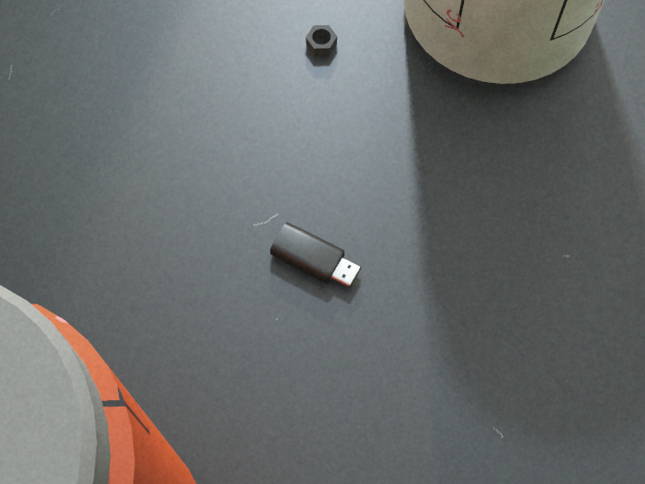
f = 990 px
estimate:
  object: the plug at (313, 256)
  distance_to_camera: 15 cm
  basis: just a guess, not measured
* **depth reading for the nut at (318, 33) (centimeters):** 35.4
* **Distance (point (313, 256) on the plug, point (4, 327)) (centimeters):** 15.8
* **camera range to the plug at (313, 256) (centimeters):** 31.5
